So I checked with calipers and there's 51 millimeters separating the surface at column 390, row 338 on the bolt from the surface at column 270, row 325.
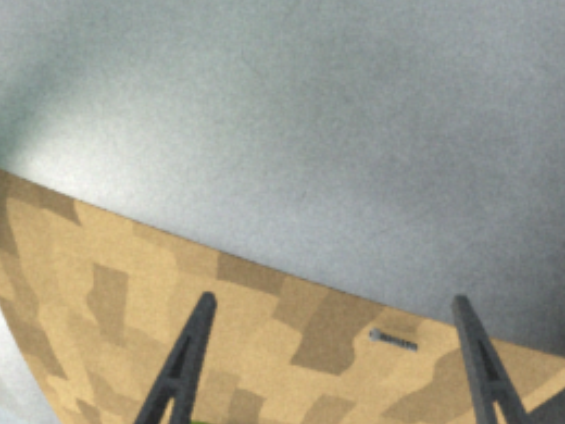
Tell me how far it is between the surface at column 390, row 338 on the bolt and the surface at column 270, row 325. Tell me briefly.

51 millimeters

